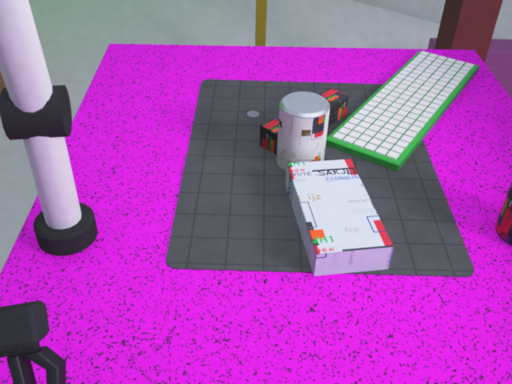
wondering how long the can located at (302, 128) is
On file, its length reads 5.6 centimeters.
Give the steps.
True size ≈ 5.6 cm (given)
Answer: 5.6 cm
